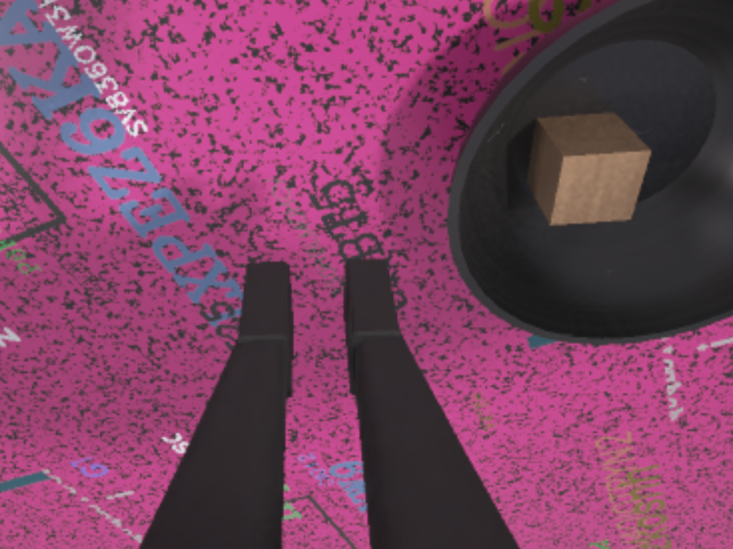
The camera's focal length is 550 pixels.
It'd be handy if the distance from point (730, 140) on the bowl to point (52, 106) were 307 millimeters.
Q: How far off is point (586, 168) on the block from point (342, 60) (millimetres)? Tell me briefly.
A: They're about 74 millimeters apart.
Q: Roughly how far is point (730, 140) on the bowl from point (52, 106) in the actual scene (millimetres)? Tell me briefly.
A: Roughly 205 millimeters.
